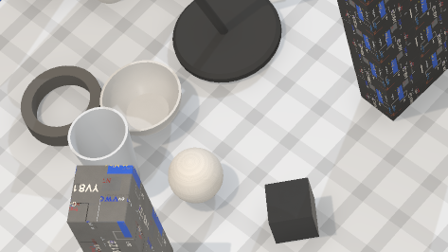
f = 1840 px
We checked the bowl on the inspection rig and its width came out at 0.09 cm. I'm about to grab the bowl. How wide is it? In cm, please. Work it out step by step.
0.09 cm can't be right, so I'll go by the picture.
Depth: about 230.4 cm
Endpoints: (117, 70), (170, 121)
Size in pixels = sqrt((170 - 117)^2 + (121 - 70)^2) = 74 px
Physical size = depth * size in pixels / focal length = 230.4 * 74 / 1840 = 9.3 cm
